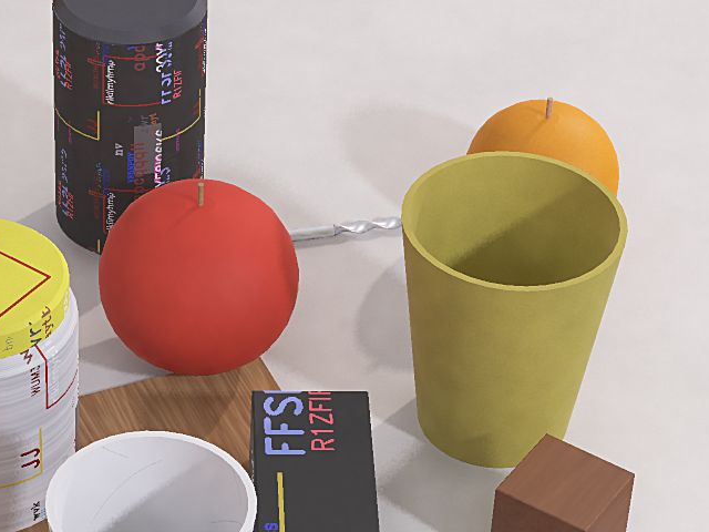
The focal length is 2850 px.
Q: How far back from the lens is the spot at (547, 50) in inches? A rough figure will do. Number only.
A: 55
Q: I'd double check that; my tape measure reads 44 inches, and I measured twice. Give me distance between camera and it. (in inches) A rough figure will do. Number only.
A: 44
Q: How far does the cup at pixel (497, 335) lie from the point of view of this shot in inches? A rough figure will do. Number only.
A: 35
